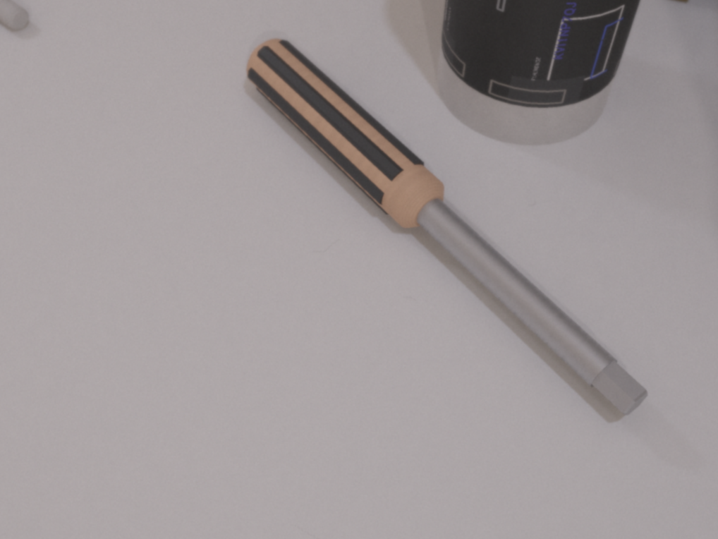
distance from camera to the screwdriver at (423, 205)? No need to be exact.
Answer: 23 cm.
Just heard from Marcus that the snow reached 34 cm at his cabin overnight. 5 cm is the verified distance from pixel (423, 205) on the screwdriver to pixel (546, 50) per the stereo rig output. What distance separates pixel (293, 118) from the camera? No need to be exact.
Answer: 24 cm.
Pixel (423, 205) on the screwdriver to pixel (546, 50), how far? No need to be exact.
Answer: 5 cm.
